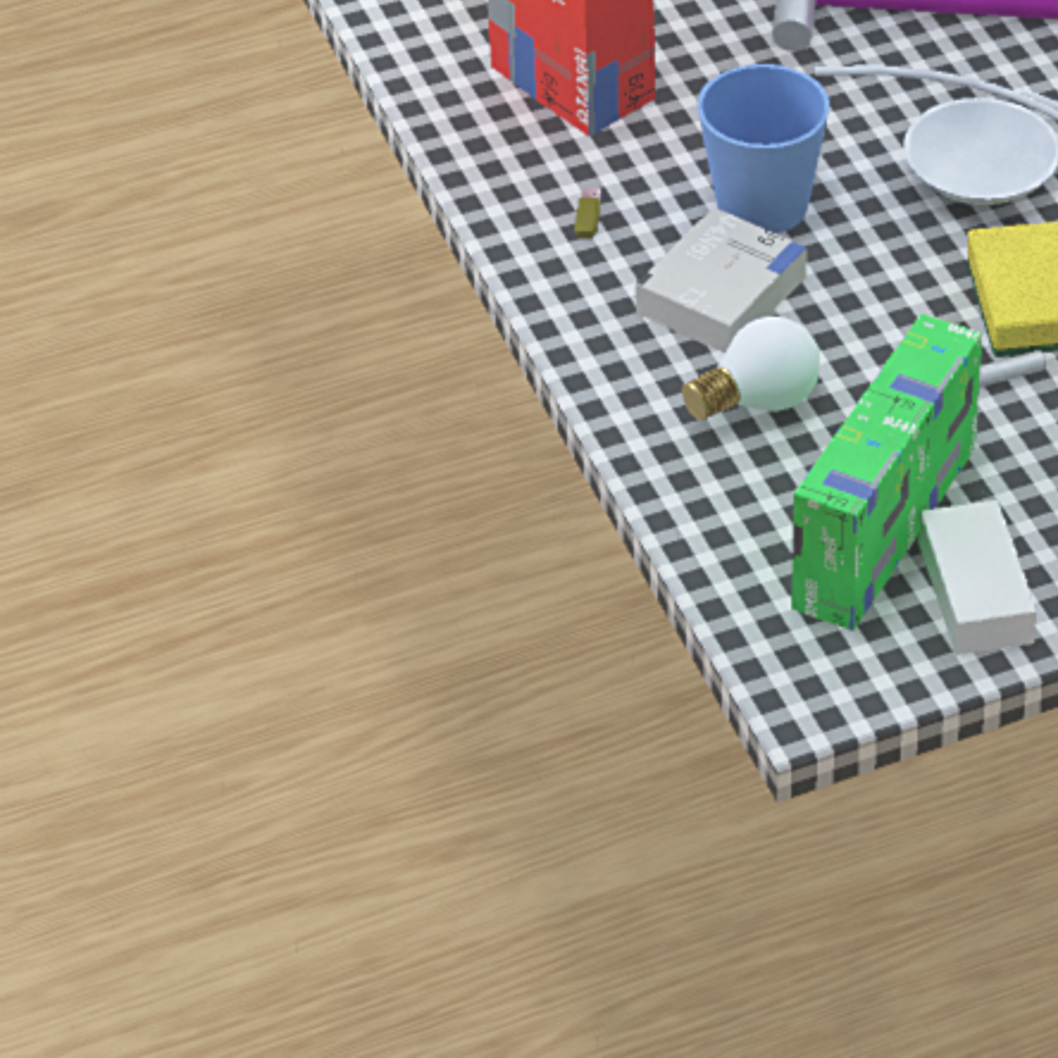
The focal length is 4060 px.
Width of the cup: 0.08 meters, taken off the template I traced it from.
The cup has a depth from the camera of 2.85 meters.
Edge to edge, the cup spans 0.08 meters.
